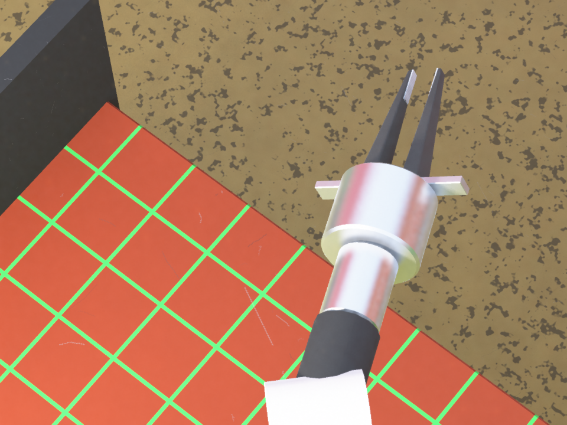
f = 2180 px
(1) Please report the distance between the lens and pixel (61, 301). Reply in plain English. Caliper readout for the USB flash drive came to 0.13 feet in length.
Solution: 5.6 feet.
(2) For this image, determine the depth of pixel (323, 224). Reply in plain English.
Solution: The camera is 8.2 feet from pixel (323, 224).
